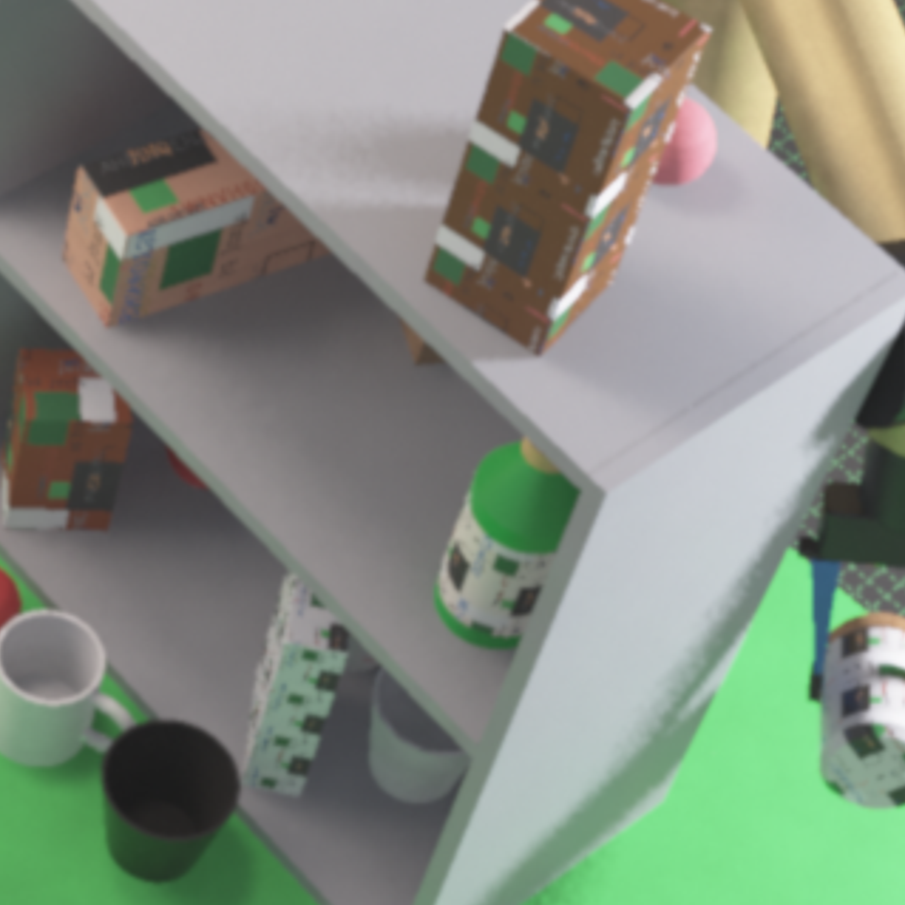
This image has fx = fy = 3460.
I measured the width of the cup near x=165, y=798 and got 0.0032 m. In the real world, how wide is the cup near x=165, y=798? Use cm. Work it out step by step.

0.0032 m can't be right, so I'll go by the picture.
Depth ≈ 222.7 cm
Edges: (103, 800), (236, 800)
Size in pixels = 236 − 103 = 133 px
Physical size = depth × size in pixels ÷ focal length = 222.7 × 133 ÷ 3460 = 8.6 cm
